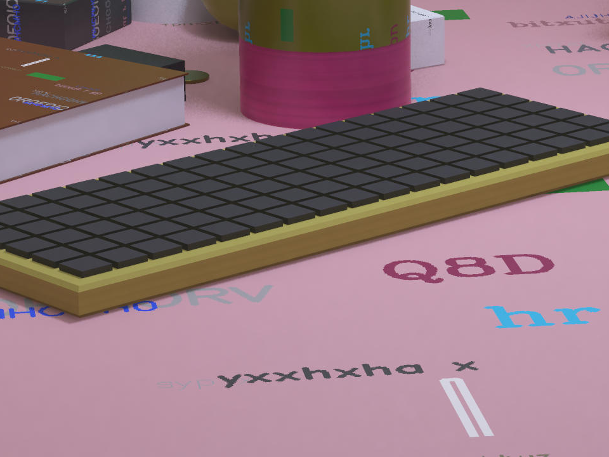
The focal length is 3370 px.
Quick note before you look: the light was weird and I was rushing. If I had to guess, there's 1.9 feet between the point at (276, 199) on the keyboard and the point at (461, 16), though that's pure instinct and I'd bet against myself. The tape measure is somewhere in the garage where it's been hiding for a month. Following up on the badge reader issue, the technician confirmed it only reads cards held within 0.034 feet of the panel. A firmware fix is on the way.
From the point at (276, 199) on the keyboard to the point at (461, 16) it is 1.5 feet.
